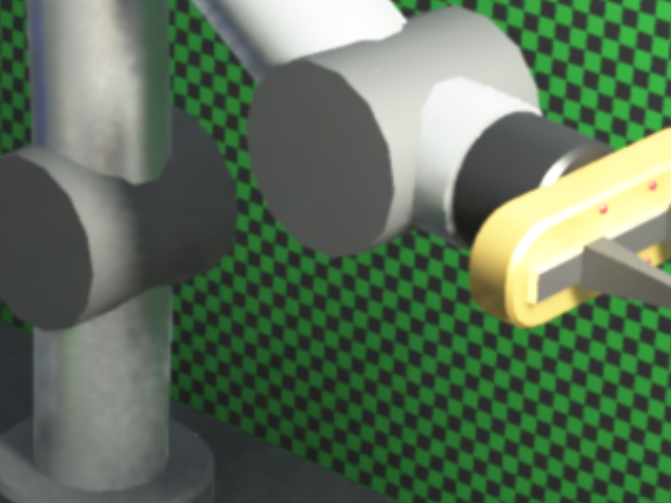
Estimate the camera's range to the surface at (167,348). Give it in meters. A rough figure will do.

1.7

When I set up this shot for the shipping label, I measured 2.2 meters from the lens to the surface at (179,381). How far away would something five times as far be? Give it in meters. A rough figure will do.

11

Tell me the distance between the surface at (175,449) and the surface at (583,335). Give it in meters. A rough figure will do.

0.3

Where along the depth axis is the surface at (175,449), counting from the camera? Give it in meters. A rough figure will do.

1.8

